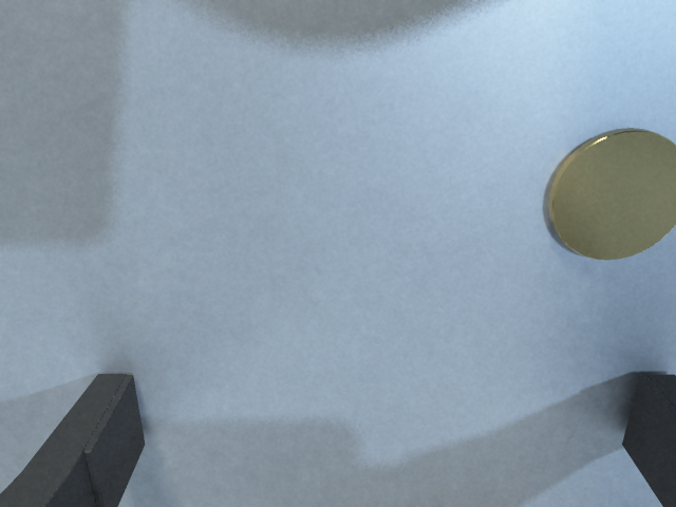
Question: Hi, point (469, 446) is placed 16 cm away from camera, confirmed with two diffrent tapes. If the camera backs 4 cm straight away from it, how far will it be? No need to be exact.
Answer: It works out to 20 cm.

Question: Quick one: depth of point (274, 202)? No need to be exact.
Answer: The camera is separated from point (274, 202) by 13 cm.

